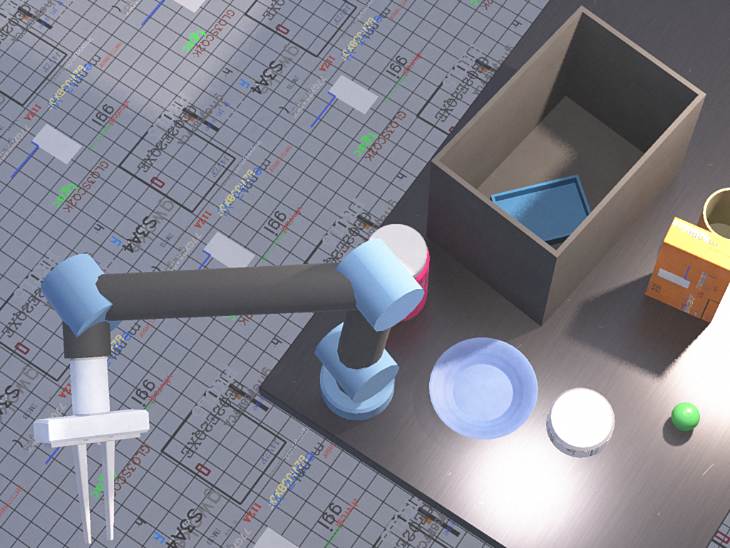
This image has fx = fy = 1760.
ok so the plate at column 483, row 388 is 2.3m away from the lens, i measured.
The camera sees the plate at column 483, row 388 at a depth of 2.3m.
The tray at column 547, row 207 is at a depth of 2.4m.
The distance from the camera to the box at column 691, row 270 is 2.24m.
